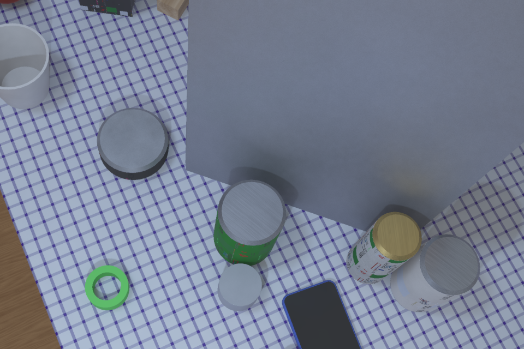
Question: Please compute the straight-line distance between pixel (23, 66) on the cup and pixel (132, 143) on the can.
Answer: around 18.7 cm

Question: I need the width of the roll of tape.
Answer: around 4.9 cm

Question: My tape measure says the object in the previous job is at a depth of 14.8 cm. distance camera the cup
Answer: around 90.4 cm

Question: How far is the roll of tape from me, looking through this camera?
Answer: around 81.1 cm

